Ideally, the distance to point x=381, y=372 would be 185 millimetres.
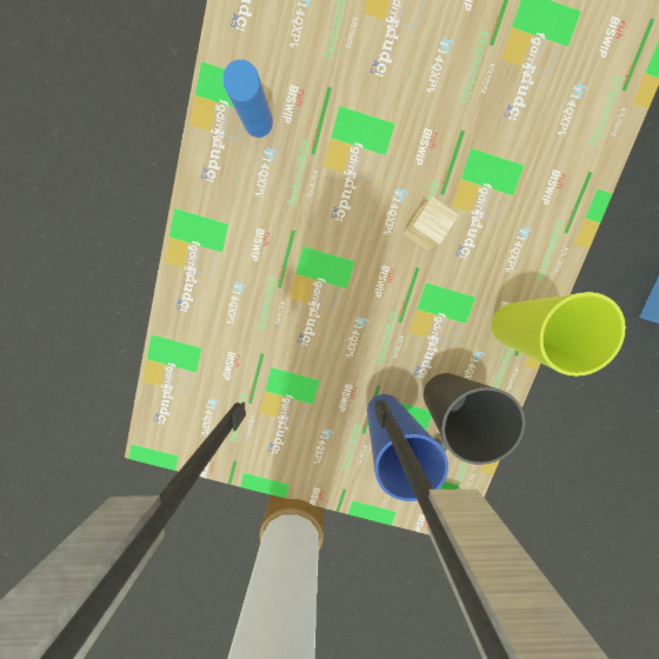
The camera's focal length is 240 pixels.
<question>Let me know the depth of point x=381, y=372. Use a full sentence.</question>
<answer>The depth at point x=381, y=372 is 323 millimetres.</answer>
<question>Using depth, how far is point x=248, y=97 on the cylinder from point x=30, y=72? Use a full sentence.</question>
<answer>Taking depth into account, point x=248, y=97 on the cylinder and point x=30, y=72 are 1312 millimetres apart.</answer>
